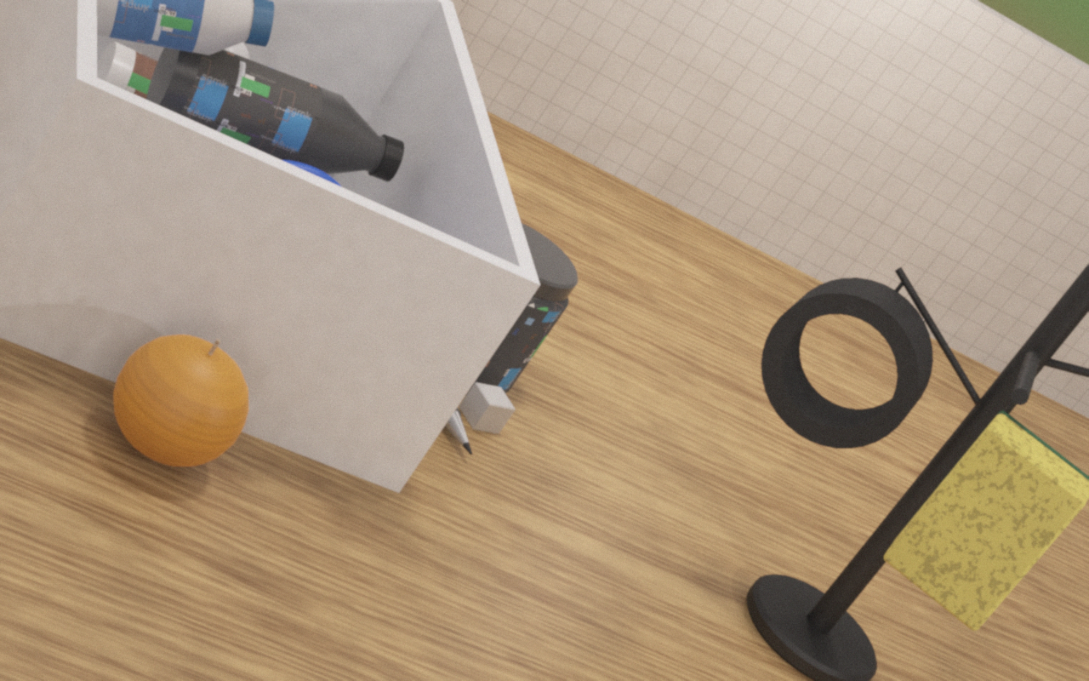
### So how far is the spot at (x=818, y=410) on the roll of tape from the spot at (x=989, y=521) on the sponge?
About 0.24 m

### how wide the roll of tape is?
About 0.1 m

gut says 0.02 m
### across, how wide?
About 0.1 m

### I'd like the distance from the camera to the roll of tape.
About 1.5 m

